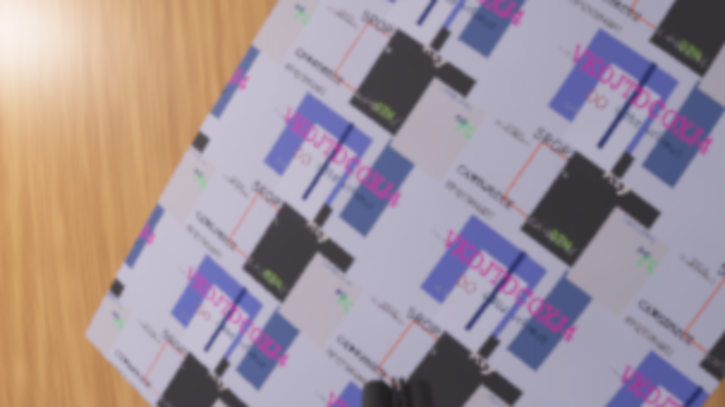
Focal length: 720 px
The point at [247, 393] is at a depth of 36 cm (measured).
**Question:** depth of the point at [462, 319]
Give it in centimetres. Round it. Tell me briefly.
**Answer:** Depth: 32 cm.

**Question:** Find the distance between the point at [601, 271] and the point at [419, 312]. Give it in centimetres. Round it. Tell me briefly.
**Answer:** I get 8 cm.

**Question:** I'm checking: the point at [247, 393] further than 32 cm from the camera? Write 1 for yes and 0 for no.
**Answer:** 1

